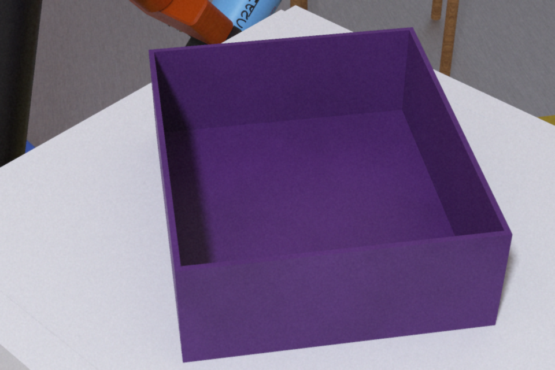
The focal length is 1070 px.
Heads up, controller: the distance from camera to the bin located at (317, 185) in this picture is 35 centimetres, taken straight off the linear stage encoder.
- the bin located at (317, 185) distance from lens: 35 centimetres.
